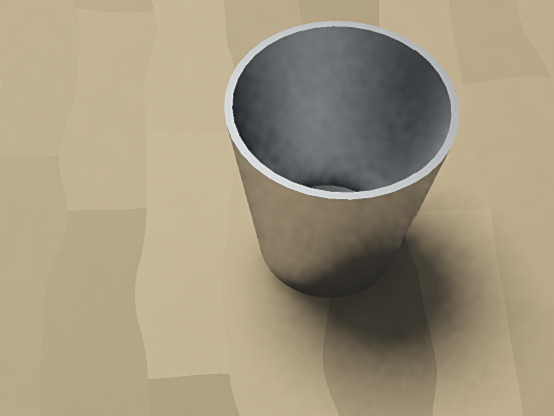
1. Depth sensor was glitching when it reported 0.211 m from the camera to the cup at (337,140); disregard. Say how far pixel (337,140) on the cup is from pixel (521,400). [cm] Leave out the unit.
13.9
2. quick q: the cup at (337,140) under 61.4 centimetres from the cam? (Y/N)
Y.
